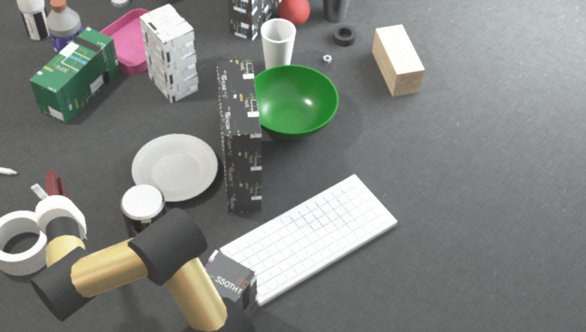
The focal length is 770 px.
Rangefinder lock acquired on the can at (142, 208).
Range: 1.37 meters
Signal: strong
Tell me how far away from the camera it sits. 1.37 meters
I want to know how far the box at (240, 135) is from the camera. about 1.33 meters
